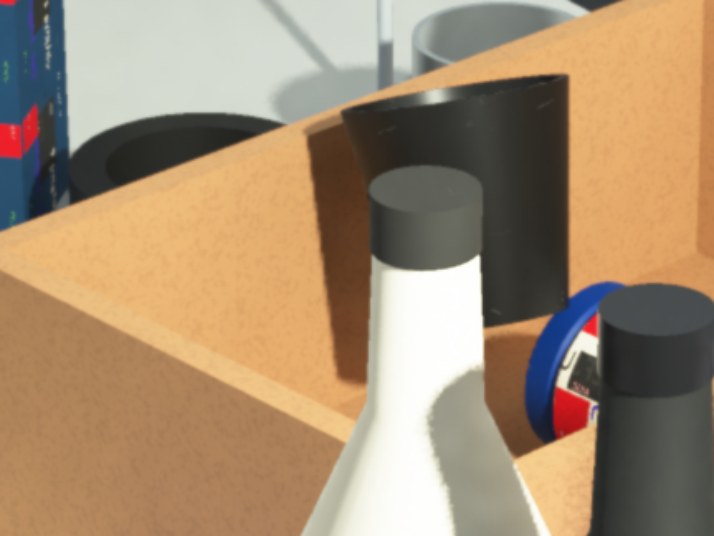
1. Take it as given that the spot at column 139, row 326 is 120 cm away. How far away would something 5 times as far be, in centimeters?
600 cm
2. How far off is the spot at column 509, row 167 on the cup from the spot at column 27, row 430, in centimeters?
approximately 15 cm
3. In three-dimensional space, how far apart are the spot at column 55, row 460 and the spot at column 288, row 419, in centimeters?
approximately 11 cm
